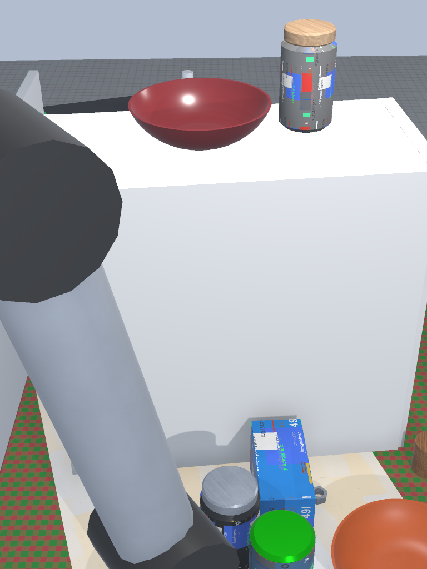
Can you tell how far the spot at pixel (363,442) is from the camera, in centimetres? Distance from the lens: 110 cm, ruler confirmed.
110 centimetres

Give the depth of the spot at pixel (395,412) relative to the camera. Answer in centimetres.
107.5 centimetres

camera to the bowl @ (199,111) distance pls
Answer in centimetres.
100.3 centimetres

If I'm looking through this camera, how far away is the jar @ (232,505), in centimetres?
88.6 centimetres

